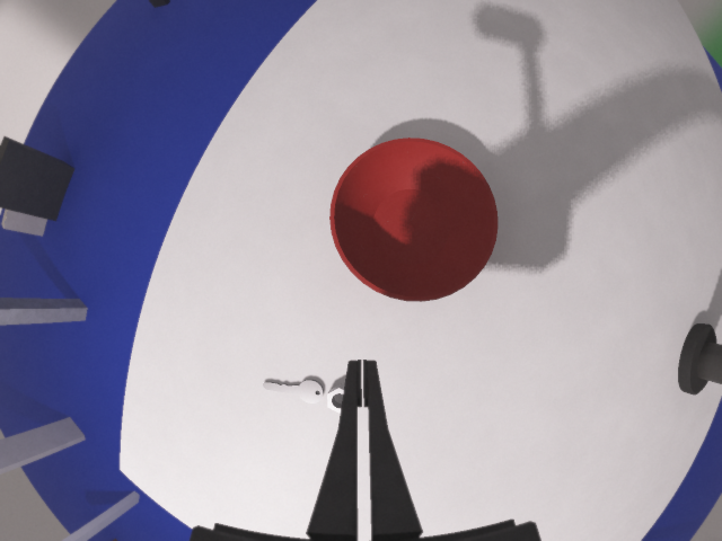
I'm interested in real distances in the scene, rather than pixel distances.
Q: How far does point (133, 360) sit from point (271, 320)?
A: 18.3cm.
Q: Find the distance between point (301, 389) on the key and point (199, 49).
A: 197.6cm.
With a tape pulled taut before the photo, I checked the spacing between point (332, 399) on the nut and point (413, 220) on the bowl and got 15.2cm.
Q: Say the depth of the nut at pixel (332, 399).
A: 20.9cm.
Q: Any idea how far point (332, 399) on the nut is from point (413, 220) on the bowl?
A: 15.2cm.
